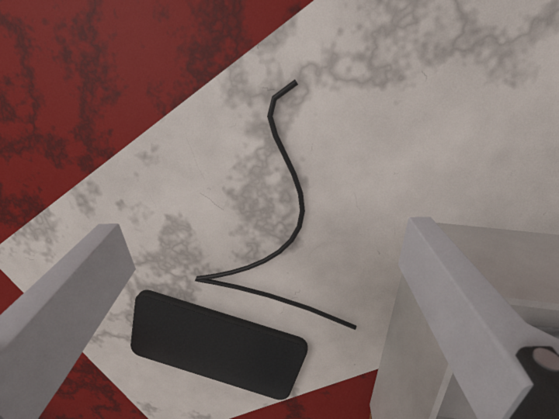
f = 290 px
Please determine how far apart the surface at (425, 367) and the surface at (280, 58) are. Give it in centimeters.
20.6
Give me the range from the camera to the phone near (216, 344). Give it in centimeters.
26.4
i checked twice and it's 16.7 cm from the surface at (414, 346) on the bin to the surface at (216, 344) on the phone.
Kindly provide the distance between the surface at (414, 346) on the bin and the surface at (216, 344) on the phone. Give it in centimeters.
16.7
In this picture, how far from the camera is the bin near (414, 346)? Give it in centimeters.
18.7
